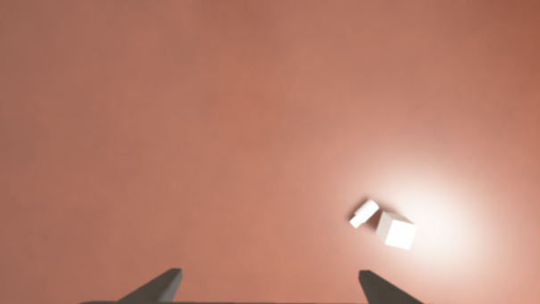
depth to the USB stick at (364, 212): 41 centimeters
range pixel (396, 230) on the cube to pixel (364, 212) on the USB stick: 4 centimeters
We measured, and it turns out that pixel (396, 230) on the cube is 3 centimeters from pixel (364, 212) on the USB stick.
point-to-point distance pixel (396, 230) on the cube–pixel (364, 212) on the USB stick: 3 centimeters
